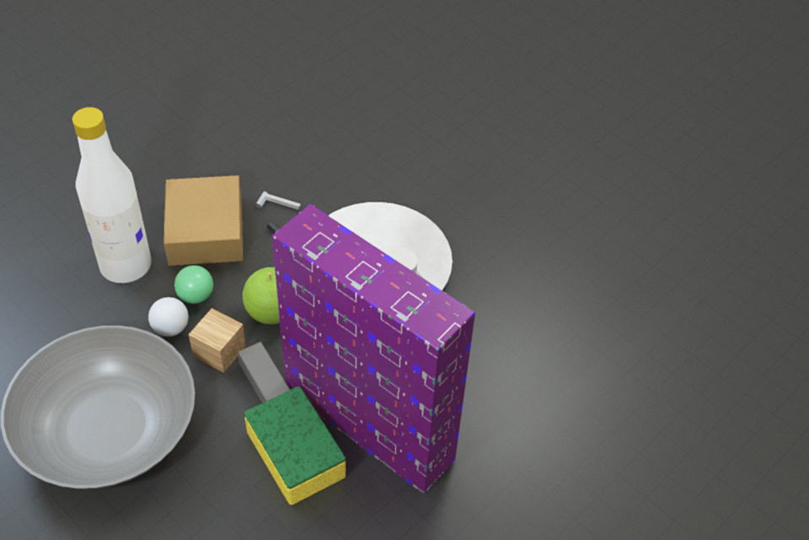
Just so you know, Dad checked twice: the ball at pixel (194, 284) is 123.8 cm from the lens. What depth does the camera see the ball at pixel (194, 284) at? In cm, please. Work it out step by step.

Distance from the camera = 123.8 cm (from the question)
Answer: 123.8 cm
